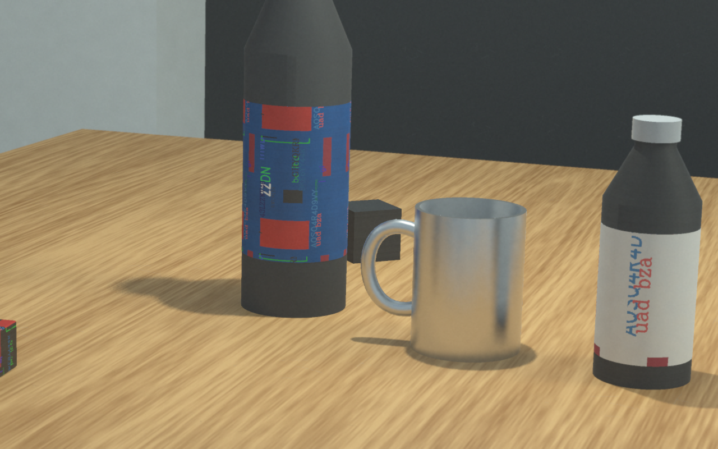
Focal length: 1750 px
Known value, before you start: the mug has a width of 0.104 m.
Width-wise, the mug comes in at 0.104 m.
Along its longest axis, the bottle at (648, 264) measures 0.161 m.
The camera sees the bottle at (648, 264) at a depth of 1.015 m.
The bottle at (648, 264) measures 0.058 m across.
